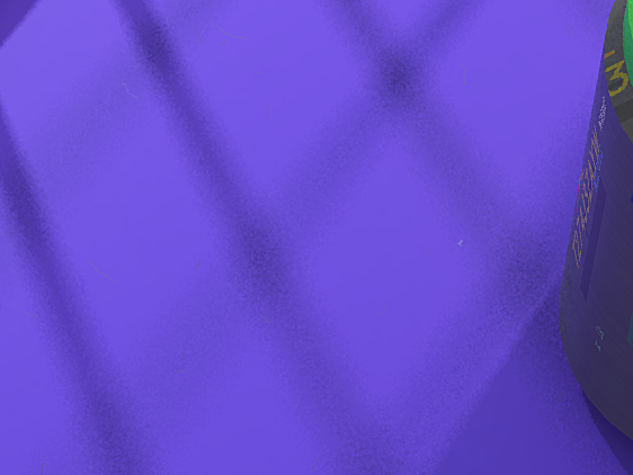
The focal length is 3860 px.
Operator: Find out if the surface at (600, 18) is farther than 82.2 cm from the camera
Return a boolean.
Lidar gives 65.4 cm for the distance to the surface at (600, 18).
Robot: False
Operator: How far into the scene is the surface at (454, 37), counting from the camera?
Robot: 65.2 cm.
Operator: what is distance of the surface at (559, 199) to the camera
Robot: The camera is 63.8 cm from the surface at (559, 199).
